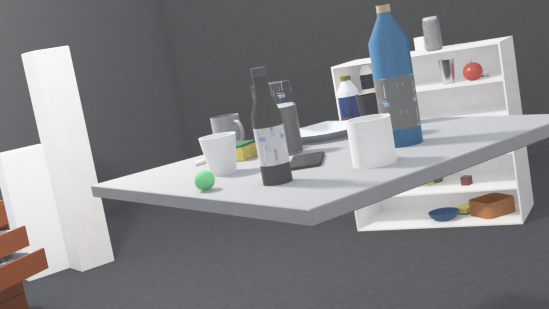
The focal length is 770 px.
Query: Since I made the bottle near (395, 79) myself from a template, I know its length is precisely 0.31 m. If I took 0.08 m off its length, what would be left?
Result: 0.23 m.
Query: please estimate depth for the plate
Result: About 2.12 m.
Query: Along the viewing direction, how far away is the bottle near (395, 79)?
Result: About 1.66 m.
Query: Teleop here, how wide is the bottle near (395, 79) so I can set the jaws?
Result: About 0.09 m.
